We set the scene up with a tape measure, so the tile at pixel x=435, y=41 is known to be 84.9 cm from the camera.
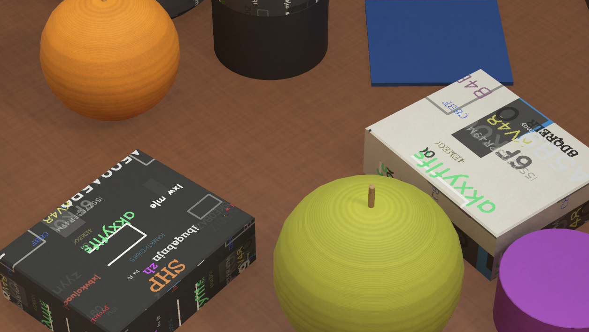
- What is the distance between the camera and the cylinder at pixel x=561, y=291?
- About 65.1 cm.
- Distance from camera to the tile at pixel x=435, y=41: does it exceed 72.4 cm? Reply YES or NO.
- YES.
